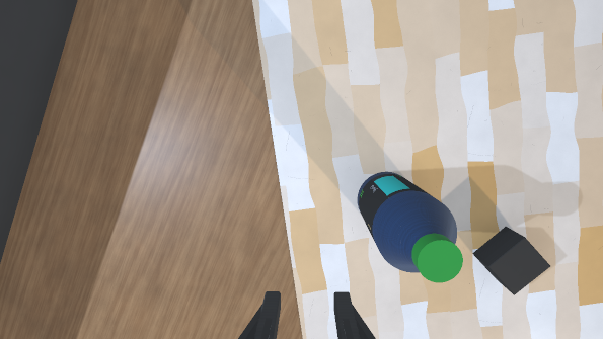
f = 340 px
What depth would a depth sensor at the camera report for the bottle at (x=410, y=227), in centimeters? 25.1
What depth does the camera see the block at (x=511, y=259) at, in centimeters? 36.3
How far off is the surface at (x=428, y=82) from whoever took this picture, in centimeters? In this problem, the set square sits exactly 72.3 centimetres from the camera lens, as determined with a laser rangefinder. 37.4
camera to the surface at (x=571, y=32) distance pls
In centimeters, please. 36.1
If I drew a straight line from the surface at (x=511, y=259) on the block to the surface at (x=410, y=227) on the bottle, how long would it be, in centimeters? 18.9
